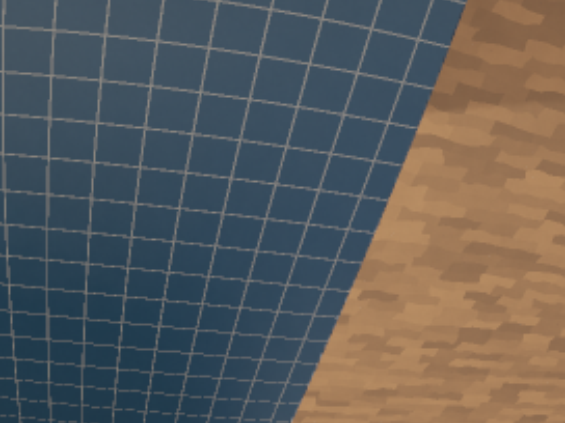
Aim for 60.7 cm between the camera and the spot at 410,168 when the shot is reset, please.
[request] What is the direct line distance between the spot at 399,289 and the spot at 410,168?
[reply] Around 32.1 cm.
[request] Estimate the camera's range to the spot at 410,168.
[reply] Its depth is about 126.5 cm.
